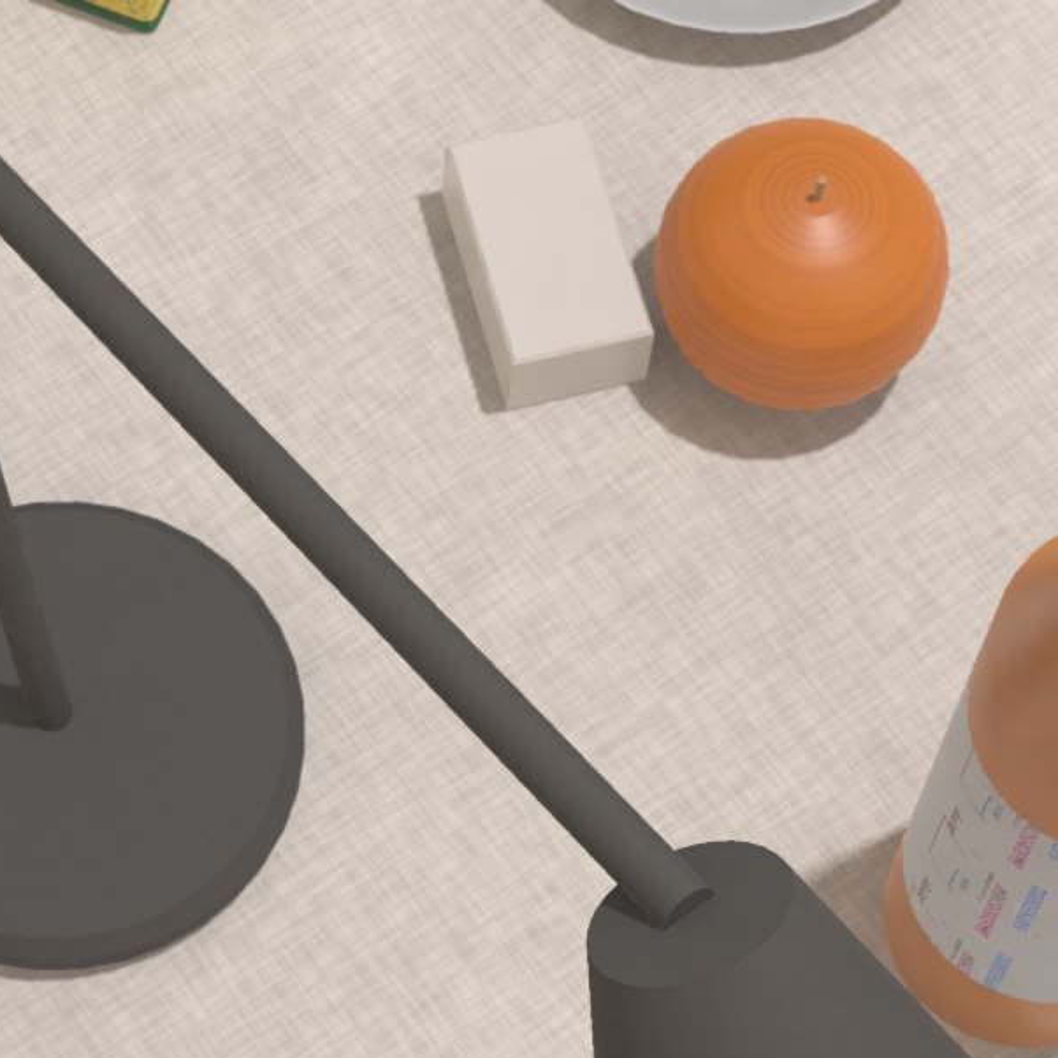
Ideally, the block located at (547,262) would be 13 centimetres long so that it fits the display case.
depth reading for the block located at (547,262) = 121 centimetres
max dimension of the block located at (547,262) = 8 centimetres
